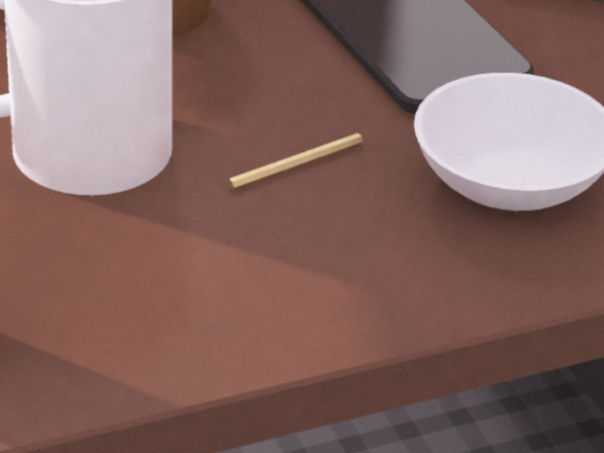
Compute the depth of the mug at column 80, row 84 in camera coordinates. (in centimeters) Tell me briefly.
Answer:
About 95.3 centimetres from the camera.
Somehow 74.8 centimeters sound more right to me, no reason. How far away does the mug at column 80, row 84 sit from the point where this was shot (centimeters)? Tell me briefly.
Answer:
Maybe 95.3 centimetres.
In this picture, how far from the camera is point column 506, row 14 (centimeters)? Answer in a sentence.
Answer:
I'd estimate 112.7 centimetres.
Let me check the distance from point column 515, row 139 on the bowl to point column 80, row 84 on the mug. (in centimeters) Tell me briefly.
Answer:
Just about 21.4 centimetres.
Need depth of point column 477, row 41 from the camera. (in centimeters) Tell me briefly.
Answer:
Somewhere near 109 centimetres.
